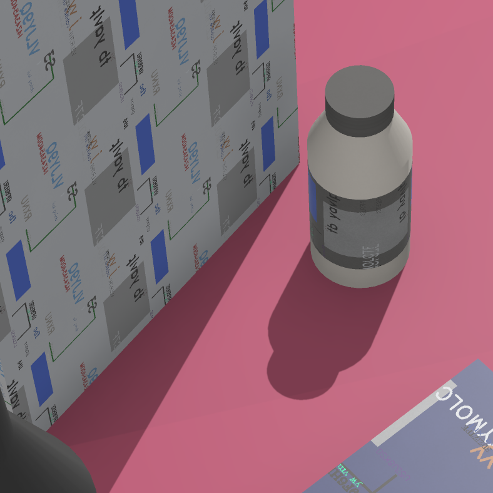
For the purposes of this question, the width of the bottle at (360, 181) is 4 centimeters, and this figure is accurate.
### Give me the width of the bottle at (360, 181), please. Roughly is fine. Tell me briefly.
The width of the bottle at (360, 181) is 4 centimeters.

